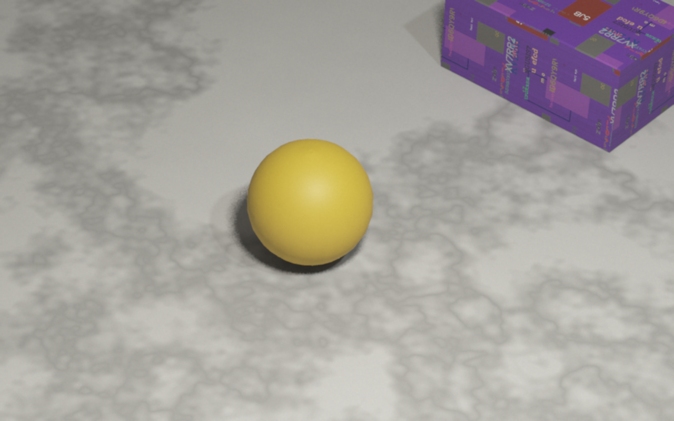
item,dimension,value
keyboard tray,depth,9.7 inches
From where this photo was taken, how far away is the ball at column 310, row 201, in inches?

Estimated at 41.1 inches.

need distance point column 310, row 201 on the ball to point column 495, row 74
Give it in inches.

Roughly 8.2 inches.

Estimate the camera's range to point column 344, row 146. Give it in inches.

Maybe 46.1 inches.

